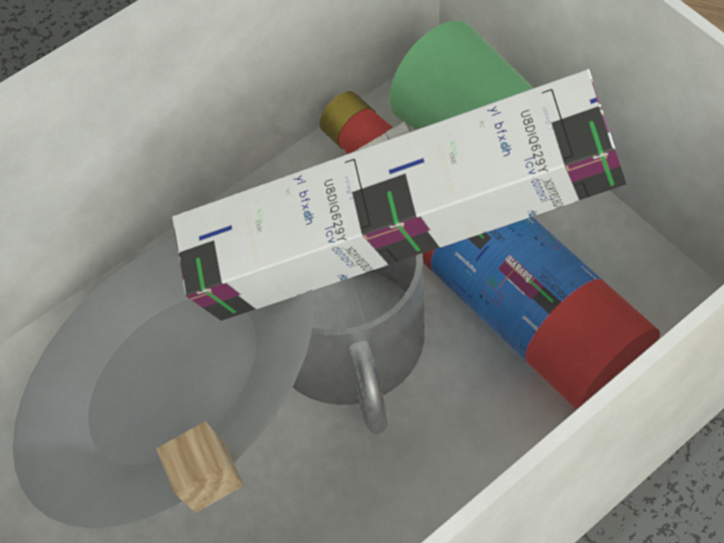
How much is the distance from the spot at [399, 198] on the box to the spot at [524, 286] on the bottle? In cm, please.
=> 12.1
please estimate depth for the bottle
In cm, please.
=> 64.4
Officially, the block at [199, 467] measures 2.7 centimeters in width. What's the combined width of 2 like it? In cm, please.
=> 5.4
